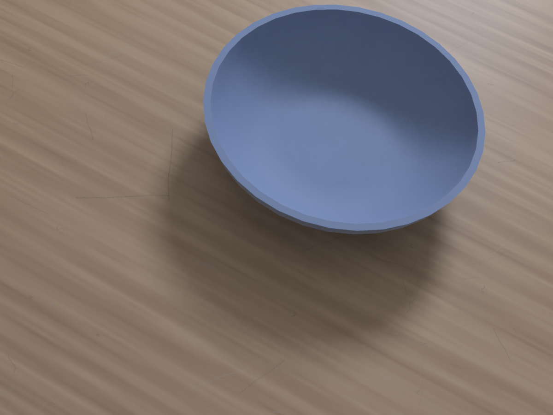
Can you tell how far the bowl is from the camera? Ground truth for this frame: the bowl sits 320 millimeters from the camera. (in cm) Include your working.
Depth = 32.0 cm (given)
So the depth is 32.0 cm.
